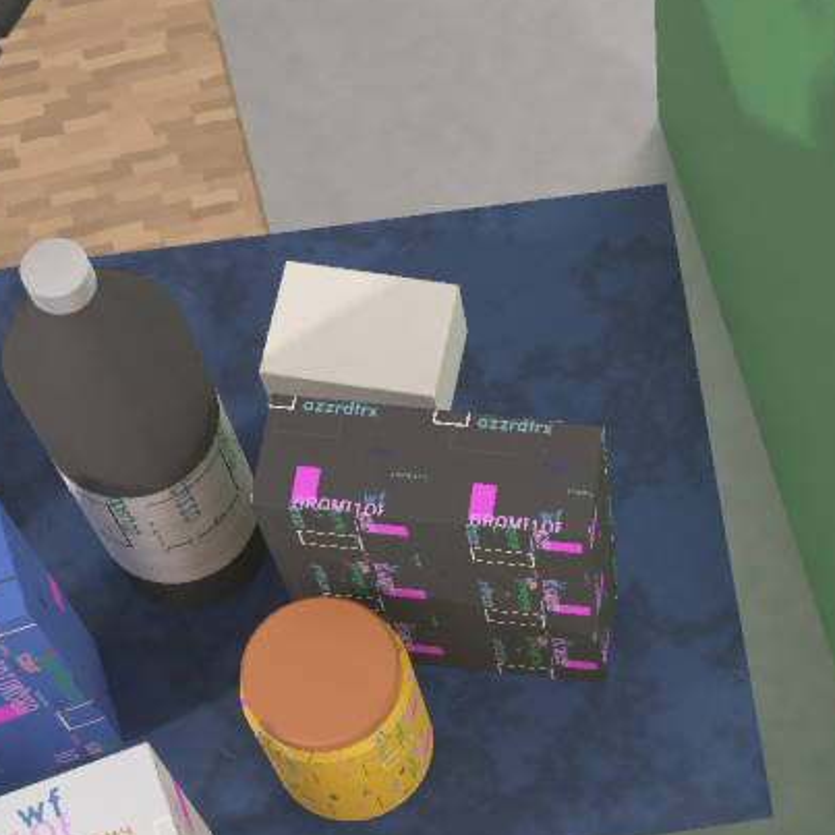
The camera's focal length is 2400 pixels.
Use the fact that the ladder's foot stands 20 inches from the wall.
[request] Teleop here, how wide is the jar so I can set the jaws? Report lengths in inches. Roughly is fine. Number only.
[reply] 3
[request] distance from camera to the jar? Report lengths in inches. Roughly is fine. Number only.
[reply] 47
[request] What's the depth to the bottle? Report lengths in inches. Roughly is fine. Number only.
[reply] 44
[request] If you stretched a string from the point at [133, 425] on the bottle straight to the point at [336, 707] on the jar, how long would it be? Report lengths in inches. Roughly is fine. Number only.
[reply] 7
